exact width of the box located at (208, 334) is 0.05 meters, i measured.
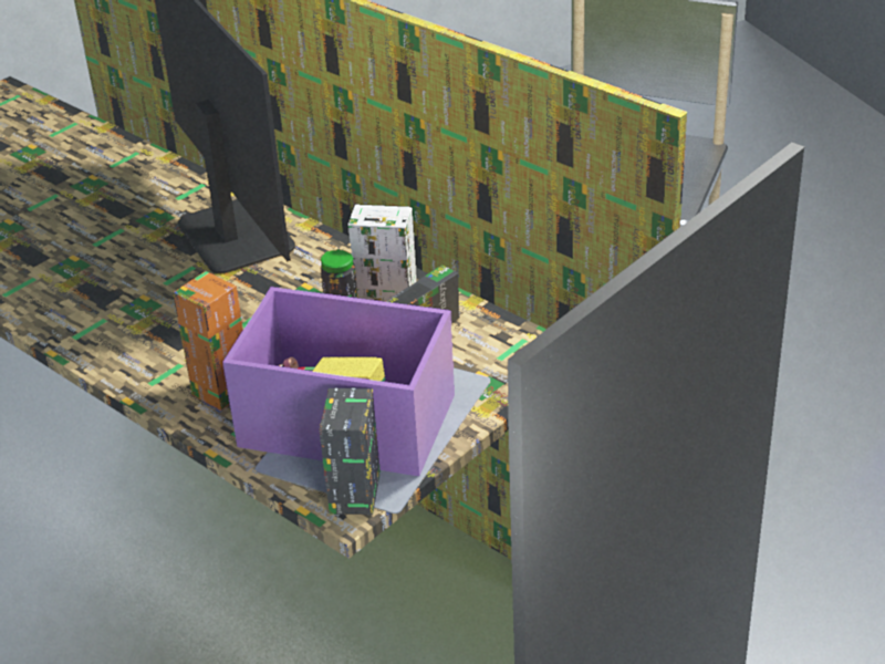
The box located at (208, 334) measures 0.05 meters across.
